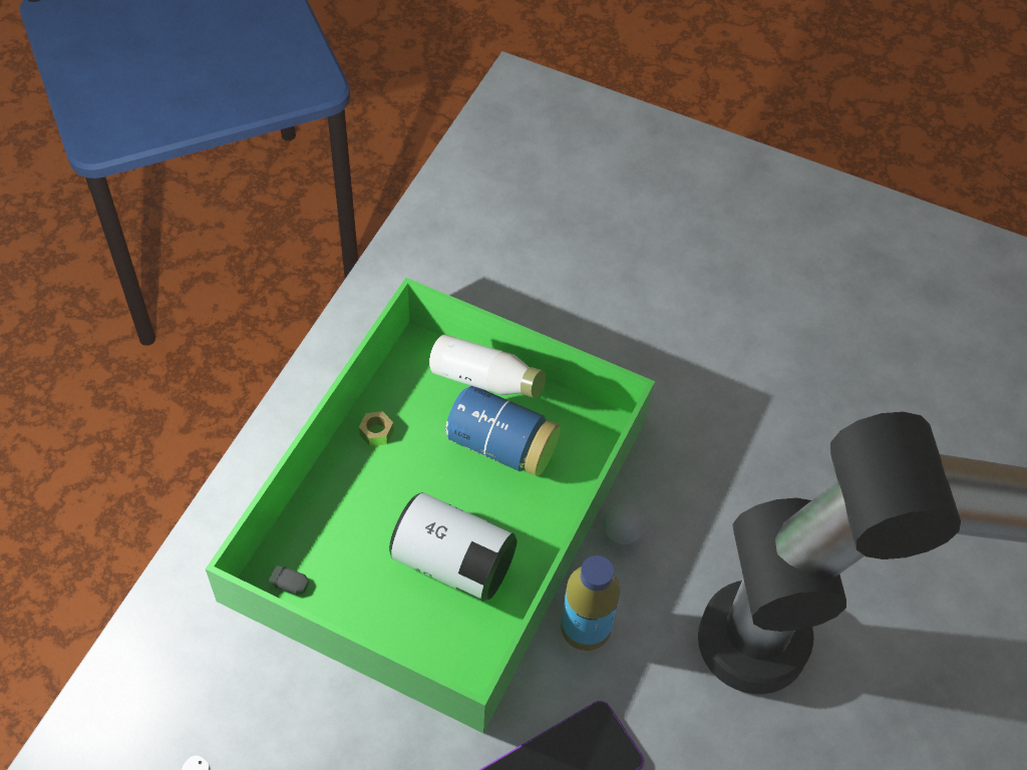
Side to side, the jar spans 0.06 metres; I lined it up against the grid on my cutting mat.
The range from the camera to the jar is 1.37 metres.
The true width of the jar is 0.06 metres.
